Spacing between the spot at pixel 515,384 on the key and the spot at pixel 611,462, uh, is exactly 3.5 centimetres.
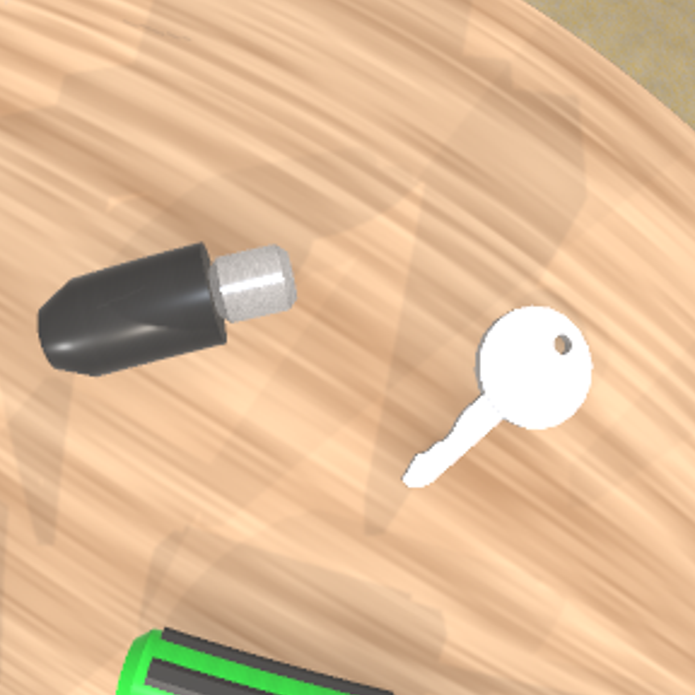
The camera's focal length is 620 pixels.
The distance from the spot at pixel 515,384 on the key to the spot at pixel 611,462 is 3.5 centimetres.
